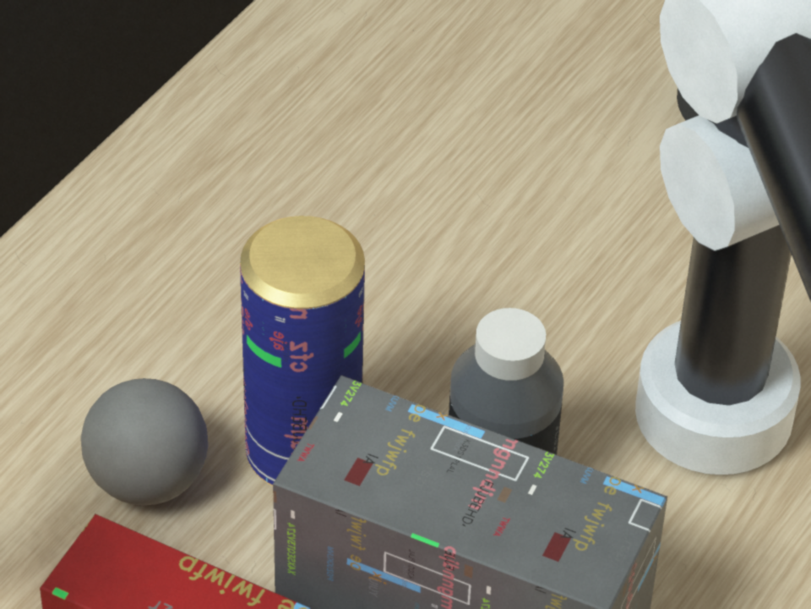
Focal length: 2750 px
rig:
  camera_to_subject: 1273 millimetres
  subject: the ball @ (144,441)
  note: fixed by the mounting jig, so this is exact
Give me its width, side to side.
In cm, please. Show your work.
Distance ≈ 127.3 cm (as stated)
Opposite edges: (81, 447), (207, 436)
Size in pixels = √((207 - 81)² + (447 - 436)²) = 126 px
Physical size = distance · size in pixels / focal length = 127.3 · 126 / 2750 = 5.8 cm
